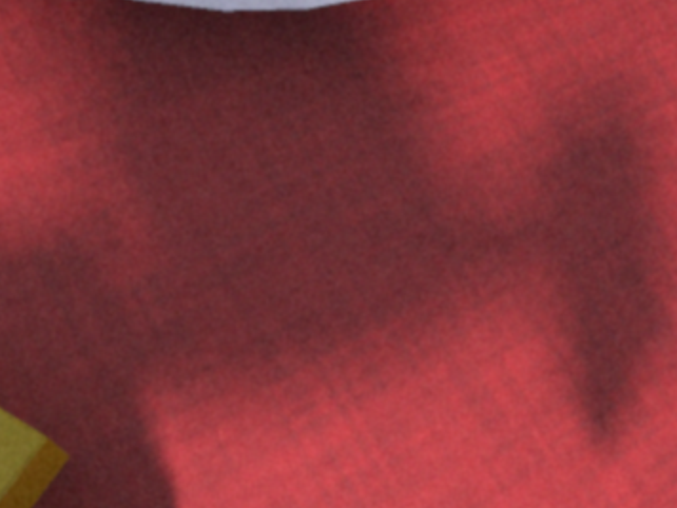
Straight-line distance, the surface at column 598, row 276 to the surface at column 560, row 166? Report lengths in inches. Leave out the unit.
1.2
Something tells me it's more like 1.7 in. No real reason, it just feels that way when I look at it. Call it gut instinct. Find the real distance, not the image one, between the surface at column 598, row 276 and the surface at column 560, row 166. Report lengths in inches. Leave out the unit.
1.2
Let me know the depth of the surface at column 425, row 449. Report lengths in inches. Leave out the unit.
6.9
